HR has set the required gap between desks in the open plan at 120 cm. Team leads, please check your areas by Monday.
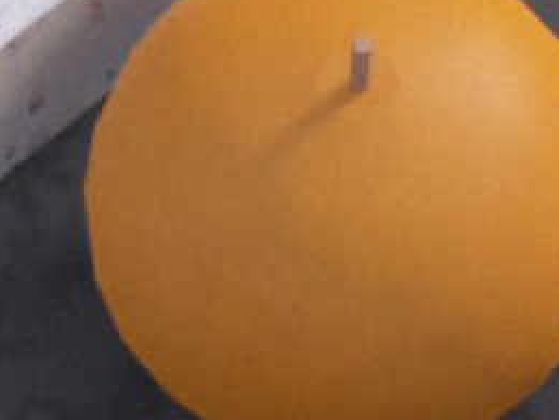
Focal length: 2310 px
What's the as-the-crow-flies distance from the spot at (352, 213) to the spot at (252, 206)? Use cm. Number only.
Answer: 1.2
